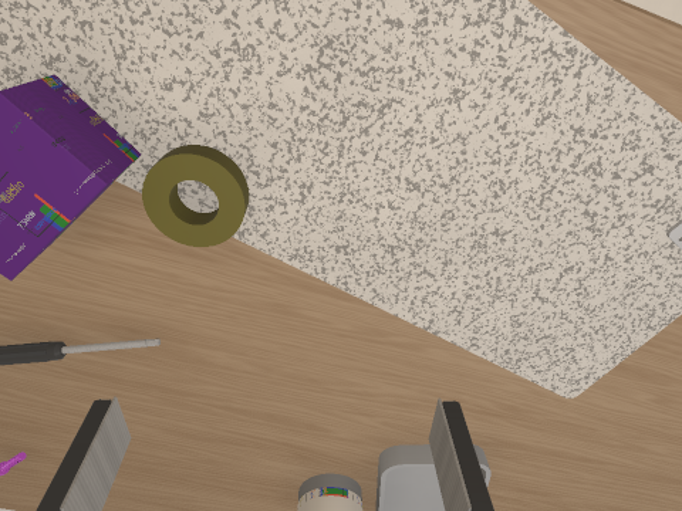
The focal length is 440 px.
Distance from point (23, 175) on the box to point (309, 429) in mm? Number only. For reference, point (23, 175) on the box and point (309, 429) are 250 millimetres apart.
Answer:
250
